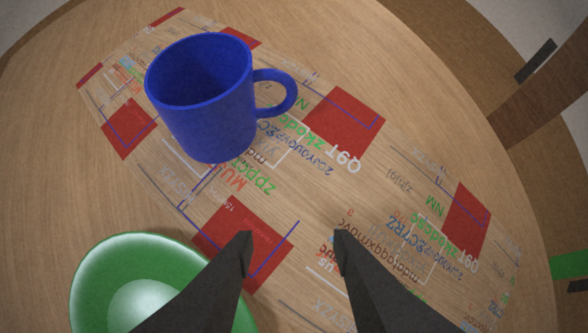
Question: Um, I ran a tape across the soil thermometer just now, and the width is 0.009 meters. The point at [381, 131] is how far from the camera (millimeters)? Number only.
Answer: 245

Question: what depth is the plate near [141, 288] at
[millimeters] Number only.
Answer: 155

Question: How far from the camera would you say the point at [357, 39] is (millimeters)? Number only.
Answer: 311

